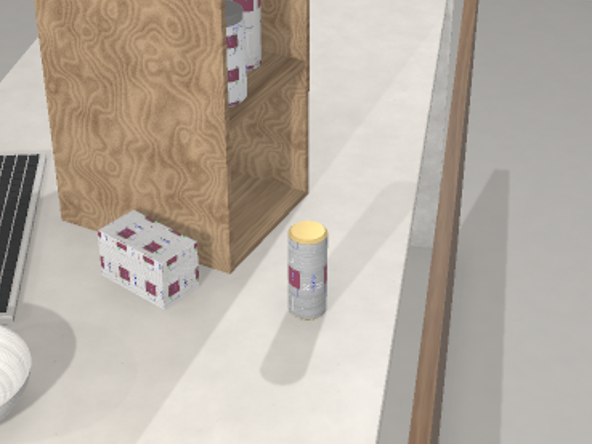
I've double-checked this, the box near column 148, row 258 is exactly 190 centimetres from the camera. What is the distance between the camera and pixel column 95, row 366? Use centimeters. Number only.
182

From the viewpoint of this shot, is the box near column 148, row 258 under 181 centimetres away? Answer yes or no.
No.

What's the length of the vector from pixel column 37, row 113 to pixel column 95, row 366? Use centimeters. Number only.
83

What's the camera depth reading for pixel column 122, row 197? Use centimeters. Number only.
205

